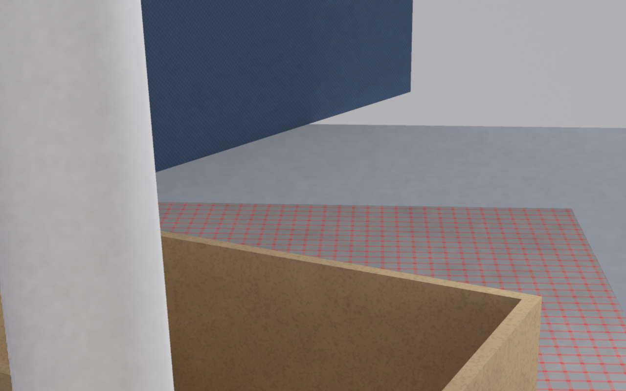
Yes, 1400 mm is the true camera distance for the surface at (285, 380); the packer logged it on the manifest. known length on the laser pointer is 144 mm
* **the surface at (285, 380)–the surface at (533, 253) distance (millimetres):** 741
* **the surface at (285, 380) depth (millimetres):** 1400
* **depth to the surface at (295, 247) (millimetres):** 2042
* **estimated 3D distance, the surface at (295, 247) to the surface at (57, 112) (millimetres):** 1362
